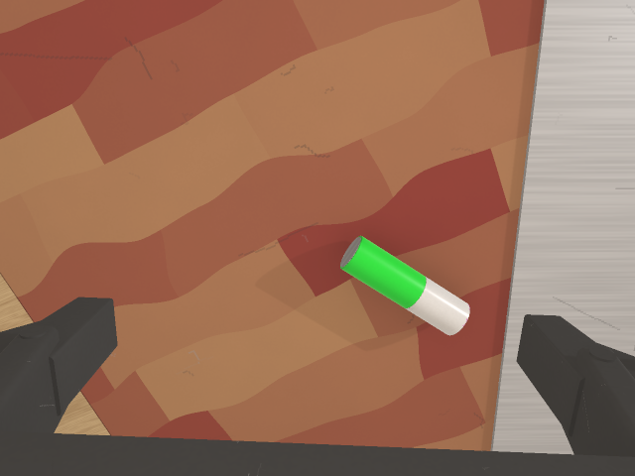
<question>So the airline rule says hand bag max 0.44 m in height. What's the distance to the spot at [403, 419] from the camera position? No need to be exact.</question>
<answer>0.21 m</answer>
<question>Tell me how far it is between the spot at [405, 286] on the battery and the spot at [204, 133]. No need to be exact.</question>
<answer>0.09 m</answer>
